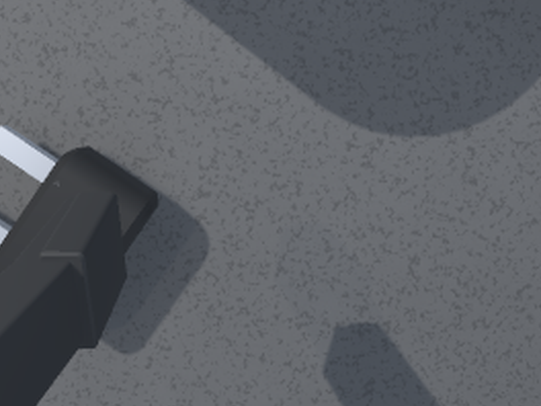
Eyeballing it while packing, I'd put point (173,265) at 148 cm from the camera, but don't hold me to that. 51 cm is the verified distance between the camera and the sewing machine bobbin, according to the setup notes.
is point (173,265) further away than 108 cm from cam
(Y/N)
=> N
